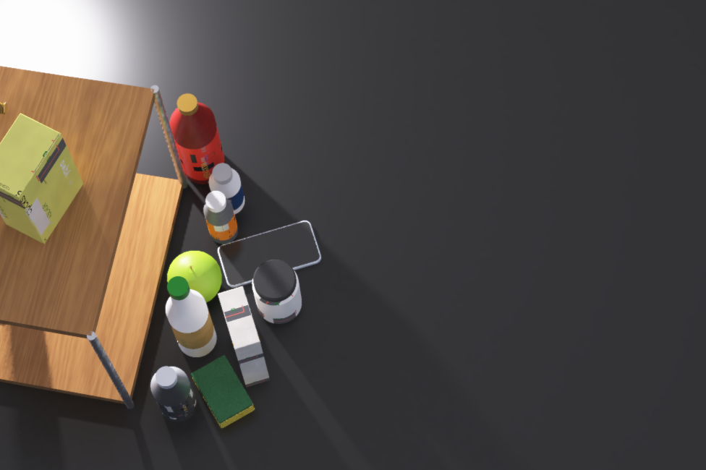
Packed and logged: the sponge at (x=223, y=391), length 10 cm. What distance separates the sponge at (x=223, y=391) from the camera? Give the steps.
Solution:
True span ≈ 10.0 cm (your figure)
Endpoints: (207, 364), (238, 418)
Span in pixels = √((238 - 207)² + (418 - 364)²) = 62 px
Focal length ≈ 1590 px
Distance = focal length · true span / span in pixels = 1590 · 10.0 / 62 = 256.5 cm
